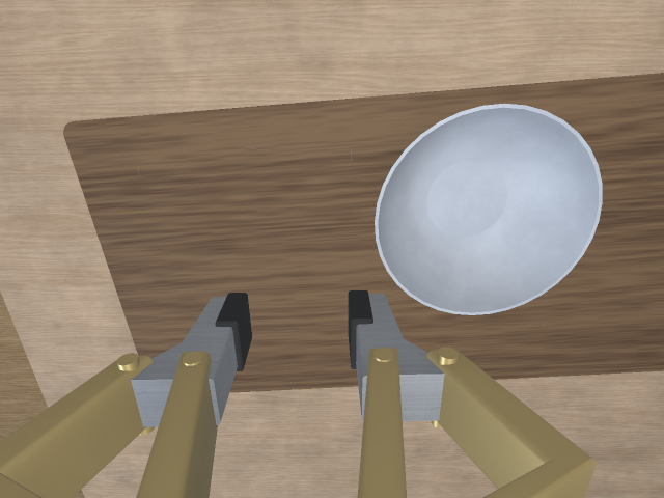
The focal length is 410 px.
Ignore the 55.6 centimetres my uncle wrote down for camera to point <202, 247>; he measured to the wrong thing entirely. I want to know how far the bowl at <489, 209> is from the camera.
41.6 centimetres
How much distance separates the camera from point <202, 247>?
44.3 centimetres
